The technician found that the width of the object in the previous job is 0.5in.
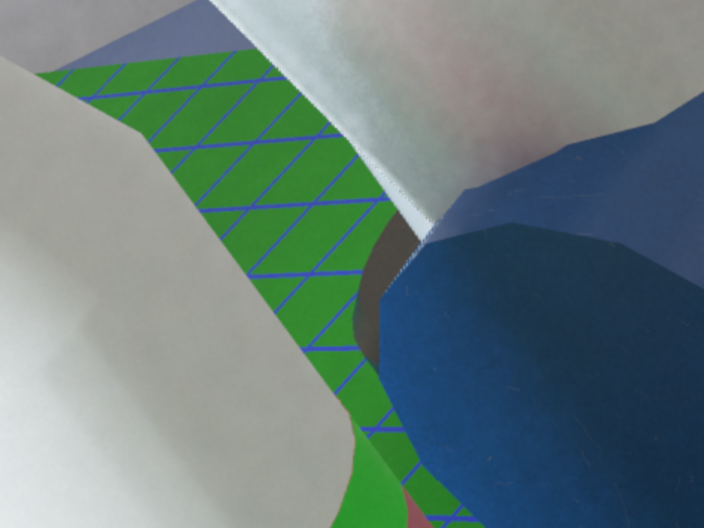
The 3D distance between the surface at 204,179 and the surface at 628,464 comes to 17.1in.
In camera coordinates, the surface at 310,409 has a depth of 18.9in.
